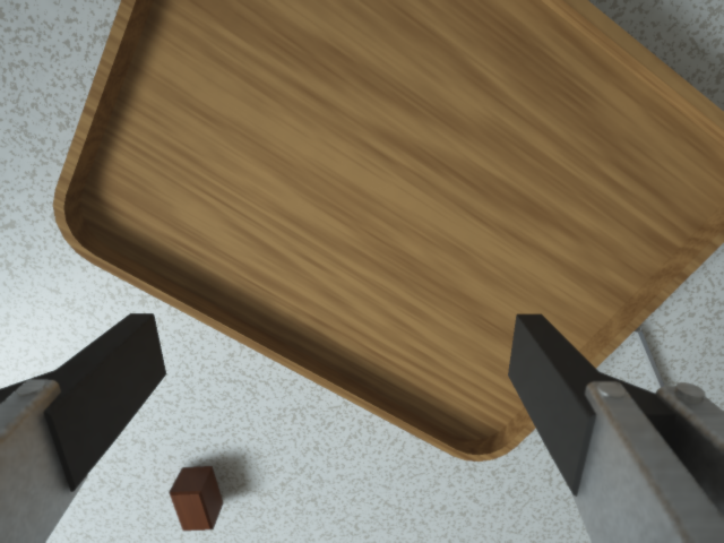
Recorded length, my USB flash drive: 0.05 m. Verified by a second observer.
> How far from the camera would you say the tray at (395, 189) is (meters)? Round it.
0.23 m
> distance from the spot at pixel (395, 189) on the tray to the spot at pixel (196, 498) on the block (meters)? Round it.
0.25 m
